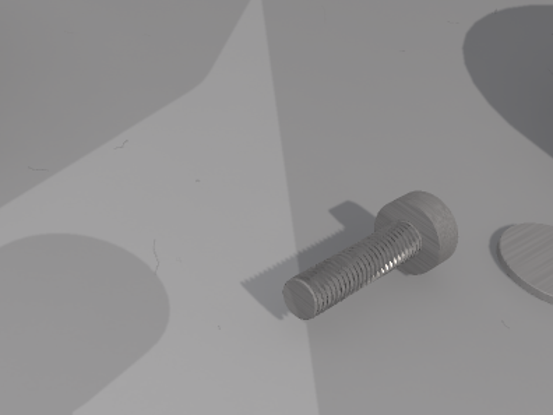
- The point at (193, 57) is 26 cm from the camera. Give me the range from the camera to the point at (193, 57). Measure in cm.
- 26 cm
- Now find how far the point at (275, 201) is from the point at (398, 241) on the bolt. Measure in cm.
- roughly 3.1 cm
